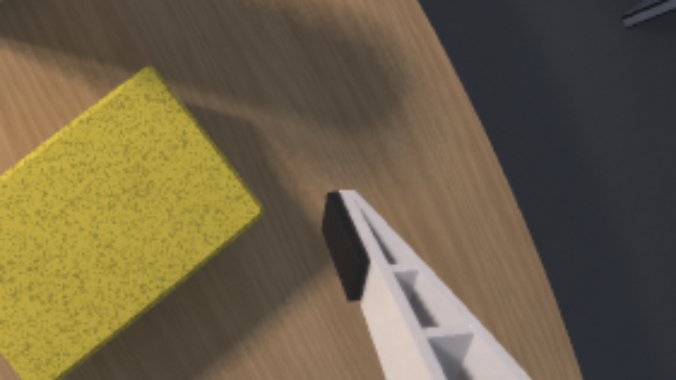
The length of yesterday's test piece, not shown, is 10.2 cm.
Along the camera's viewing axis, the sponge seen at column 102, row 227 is 20.2 cm out.
